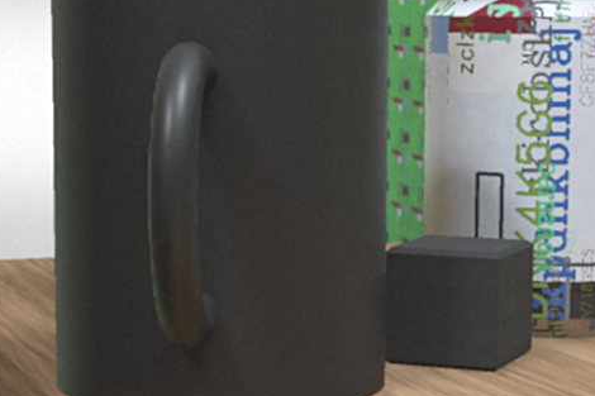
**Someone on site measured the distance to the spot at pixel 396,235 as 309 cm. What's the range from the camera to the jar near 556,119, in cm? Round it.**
52 cm.

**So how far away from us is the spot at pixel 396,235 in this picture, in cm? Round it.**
309 cm.

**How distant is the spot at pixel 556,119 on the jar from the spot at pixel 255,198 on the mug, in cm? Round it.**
12 cm.

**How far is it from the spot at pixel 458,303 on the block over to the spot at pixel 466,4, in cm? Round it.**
9 cm.

